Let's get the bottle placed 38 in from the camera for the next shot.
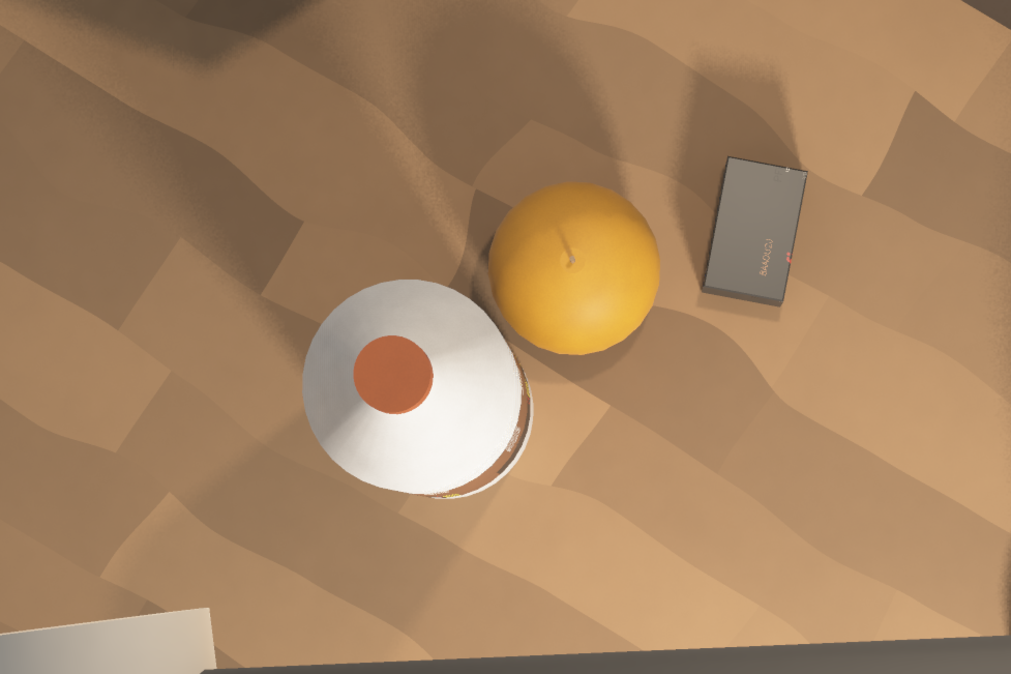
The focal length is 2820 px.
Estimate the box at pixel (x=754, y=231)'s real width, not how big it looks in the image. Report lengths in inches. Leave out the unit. 1.6
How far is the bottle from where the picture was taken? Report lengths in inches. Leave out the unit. 43
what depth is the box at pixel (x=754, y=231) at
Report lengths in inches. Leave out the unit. 54.1
